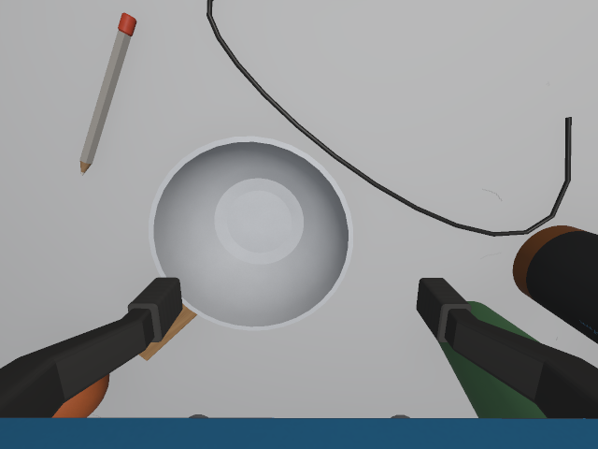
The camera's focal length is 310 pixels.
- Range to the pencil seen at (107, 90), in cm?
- The camera is separated from the pencil seen at (107, 90) by 19.9 centimetres.
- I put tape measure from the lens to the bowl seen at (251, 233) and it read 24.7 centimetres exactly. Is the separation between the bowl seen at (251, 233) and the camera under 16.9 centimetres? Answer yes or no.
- No
